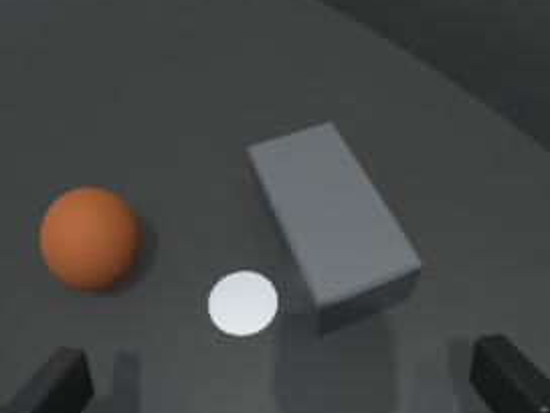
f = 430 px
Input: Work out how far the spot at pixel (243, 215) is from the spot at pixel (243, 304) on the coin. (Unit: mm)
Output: roughly 41 millimetres
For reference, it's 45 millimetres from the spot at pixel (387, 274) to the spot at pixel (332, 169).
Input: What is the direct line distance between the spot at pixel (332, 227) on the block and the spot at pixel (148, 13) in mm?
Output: roughly 252 millimetres
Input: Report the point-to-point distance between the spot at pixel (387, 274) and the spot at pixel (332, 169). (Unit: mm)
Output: 45 millimetres
